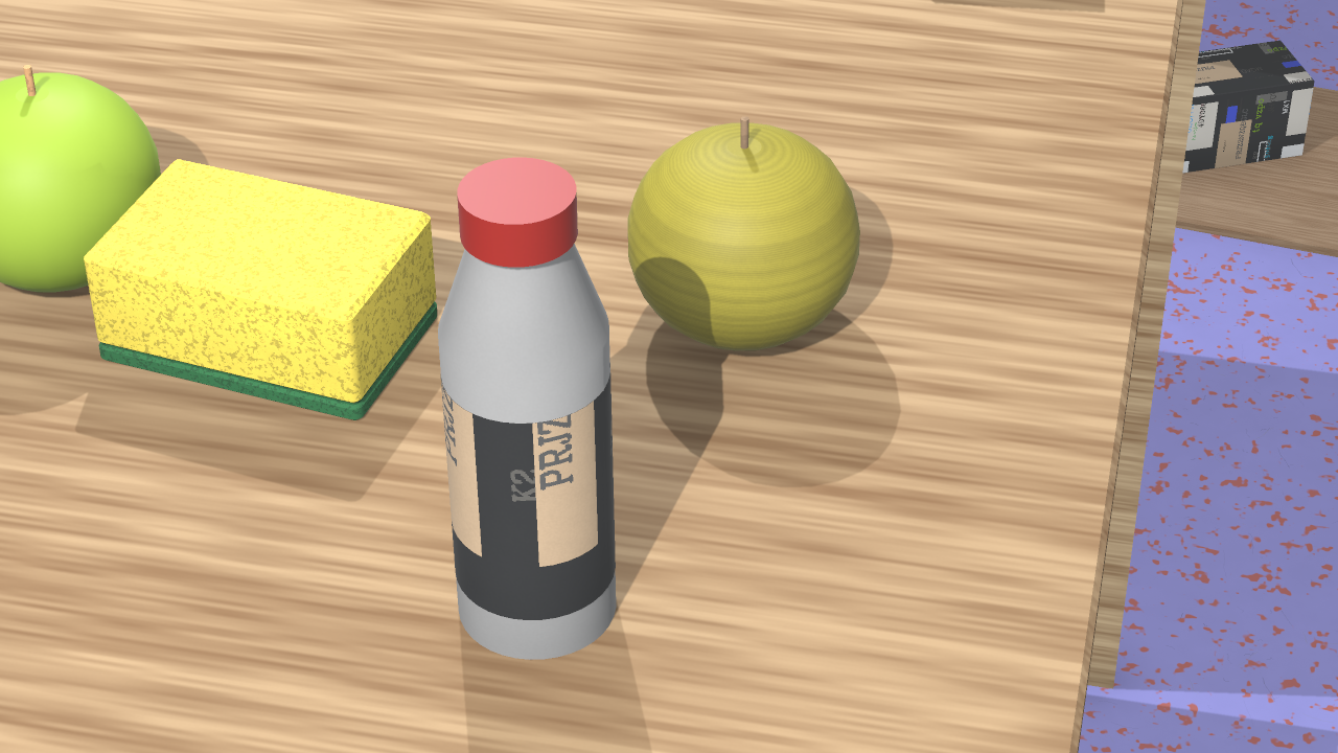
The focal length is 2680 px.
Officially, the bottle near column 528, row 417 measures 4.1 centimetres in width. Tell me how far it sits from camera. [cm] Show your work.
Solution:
Actual size = 4.1 cm, as given
Endpoints: (444, 411), (611, 405)
Size in pixels = √((611 − 444)² + (411 − 405)²) = 167 px
Distance = focal length × actual size / size in pixels = 2680 × 4.1 / 167 = 65.8 cm
